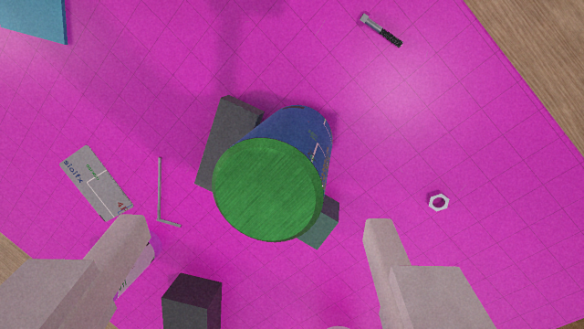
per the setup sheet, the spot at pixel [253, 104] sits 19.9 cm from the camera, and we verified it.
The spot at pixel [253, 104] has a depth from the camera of 19.9 cm.
